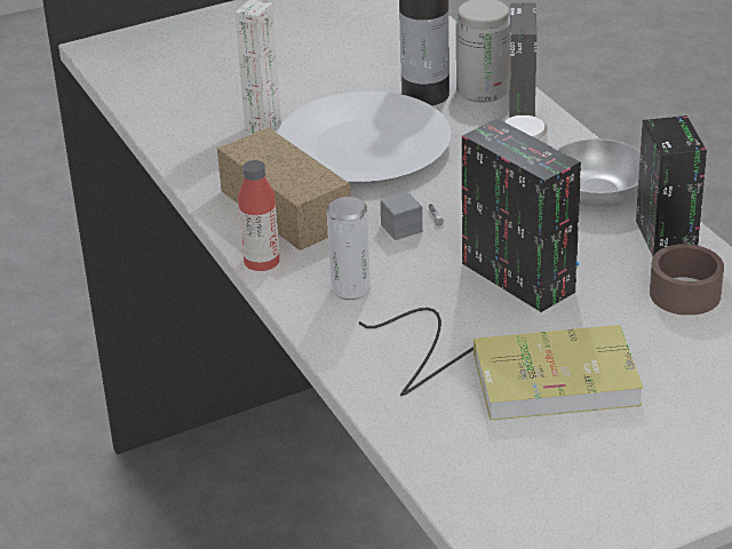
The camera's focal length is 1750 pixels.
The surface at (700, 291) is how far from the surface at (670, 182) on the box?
0.16 meters.
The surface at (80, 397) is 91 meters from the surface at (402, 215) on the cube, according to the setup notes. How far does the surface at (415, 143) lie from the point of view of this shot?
2.63 meters.
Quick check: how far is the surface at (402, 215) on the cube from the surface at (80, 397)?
That 91 meters doesn't fit this picture. I'd estimate 1.4 meters.
